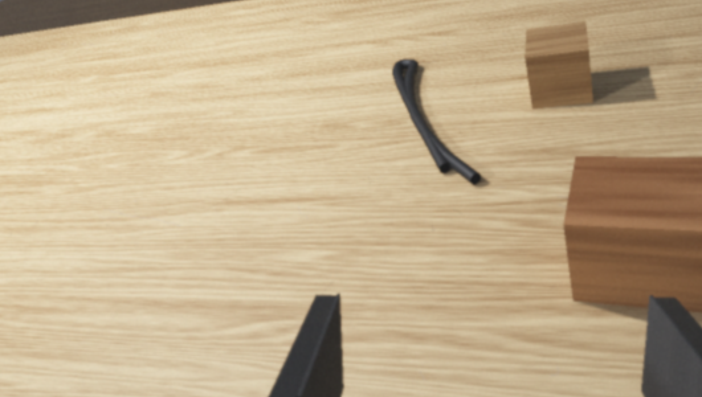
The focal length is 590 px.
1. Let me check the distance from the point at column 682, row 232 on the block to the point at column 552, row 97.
My estimate is 6 inches.
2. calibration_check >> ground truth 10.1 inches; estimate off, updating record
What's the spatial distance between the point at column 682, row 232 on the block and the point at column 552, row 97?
I get 10.1 inches.
